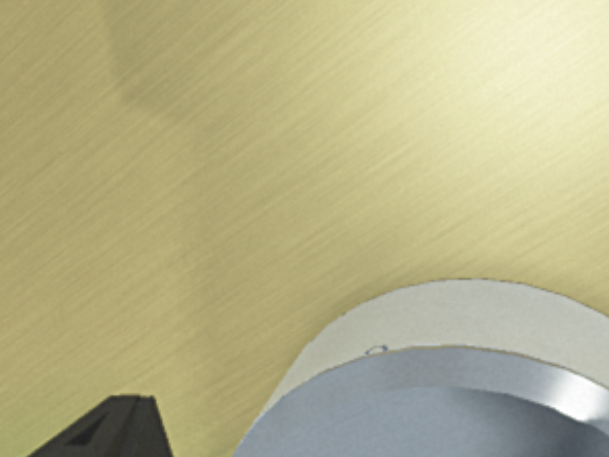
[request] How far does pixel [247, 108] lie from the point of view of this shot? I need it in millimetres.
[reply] 140 mm
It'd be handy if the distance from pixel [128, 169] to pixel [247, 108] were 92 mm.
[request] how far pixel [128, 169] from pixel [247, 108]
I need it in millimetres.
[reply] 27 mm
